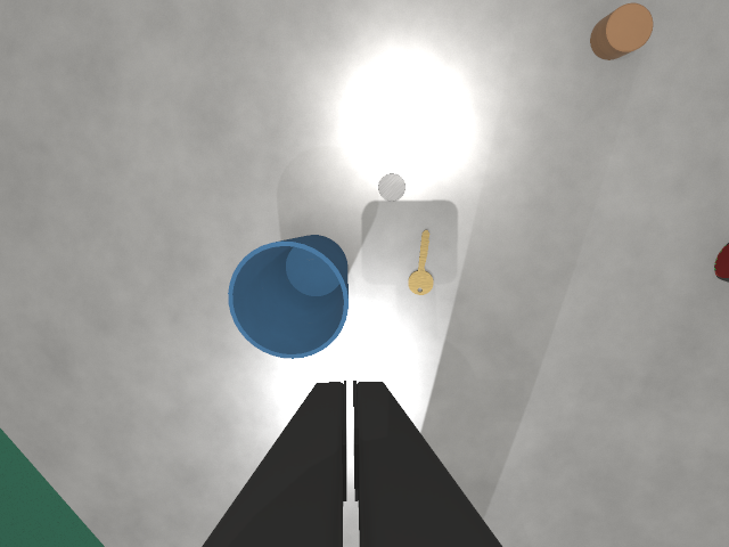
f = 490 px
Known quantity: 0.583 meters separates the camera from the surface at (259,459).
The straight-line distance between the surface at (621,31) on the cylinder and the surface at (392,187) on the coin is 0.236 meters.
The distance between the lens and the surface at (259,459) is 0.583 meters.
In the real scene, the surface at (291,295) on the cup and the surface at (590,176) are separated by 0.321 meters, point to point.
